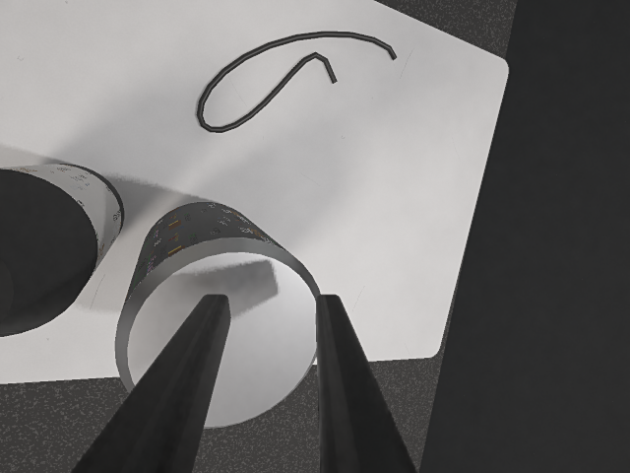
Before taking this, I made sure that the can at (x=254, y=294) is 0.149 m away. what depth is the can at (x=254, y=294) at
0.149 m
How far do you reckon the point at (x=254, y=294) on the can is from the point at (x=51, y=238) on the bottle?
0.077 m
